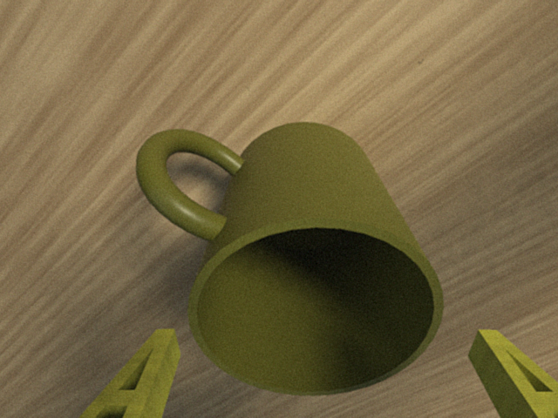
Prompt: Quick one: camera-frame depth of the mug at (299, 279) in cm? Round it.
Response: Around 18 cm.

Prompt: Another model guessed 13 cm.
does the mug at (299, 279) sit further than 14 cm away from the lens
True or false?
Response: True

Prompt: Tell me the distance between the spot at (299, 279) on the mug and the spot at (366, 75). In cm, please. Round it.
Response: Roughly 11 cm.

